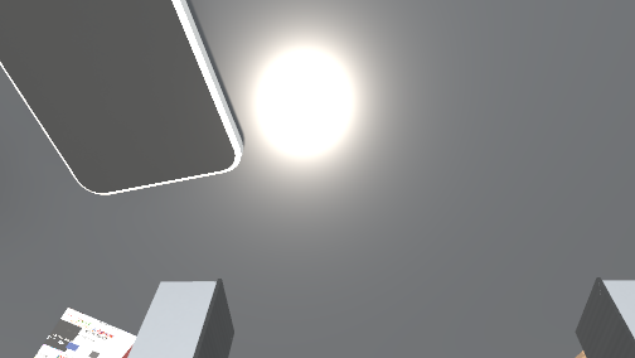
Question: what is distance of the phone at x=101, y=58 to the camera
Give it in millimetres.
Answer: 176 millimeters

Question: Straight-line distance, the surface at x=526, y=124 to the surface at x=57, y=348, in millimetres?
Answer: 279 millimeters

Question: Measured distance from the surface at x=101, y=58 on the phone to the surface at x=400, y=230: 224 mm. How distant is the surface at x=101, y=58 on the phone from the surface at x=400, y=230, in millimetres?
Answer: 224 millimeters

